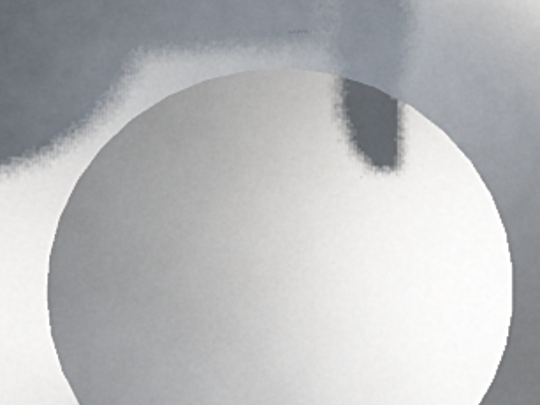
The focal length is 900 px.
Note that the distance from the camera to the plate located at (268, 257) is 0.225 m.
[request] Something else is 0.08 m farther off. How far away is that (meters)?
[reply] 0.305 m
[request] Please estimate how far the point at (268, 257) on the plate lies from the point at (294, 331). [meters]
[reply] 0.02 m
